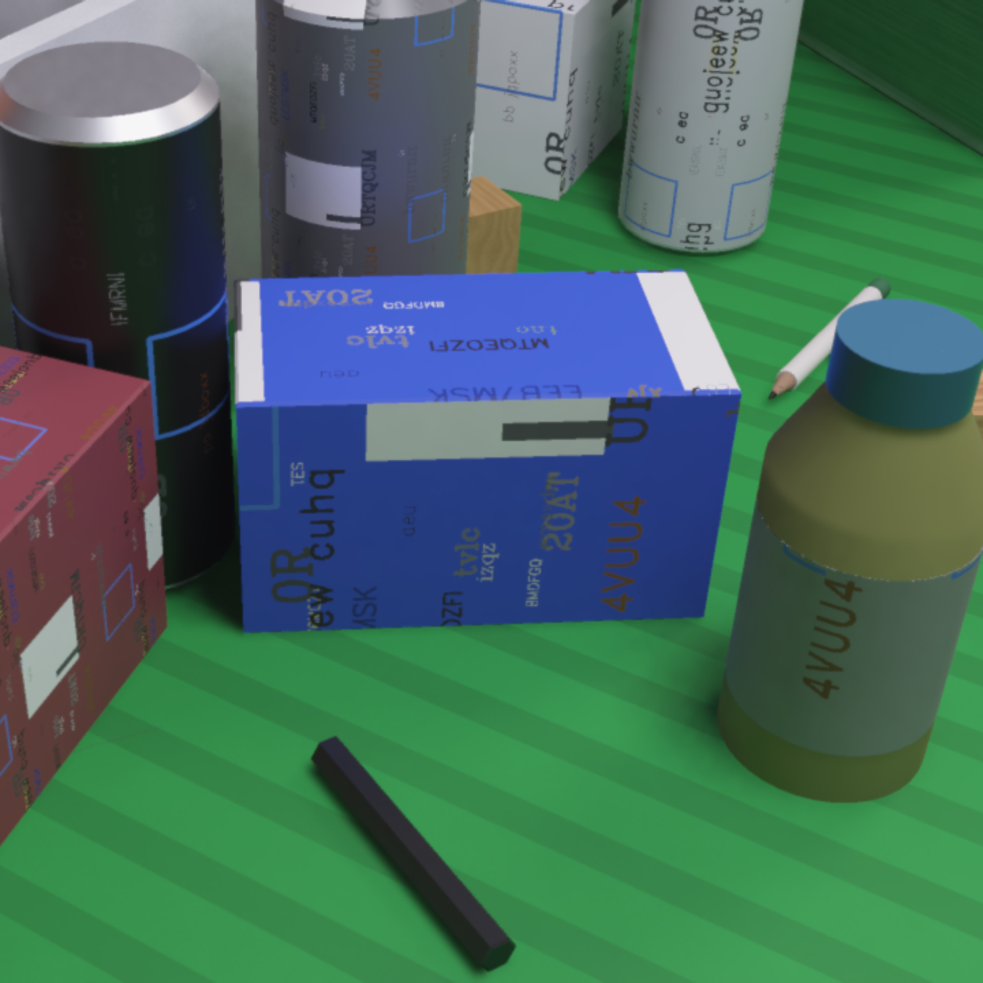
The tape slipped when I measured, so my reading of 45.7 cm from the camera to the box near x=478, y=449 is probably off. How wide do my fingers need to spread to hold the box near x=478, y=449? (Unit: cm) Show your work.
Distance ≈ 41.0 cm
Edge pixels: (238, 456), (732, 442)
Apparent size = √((732 − 238)² + (456 − 442)²) = 494 px
Focal length ≈ 1710 px
True size = distance × apparent size / focal length = 41.0 × 494 / 1710 = 11.8 cm
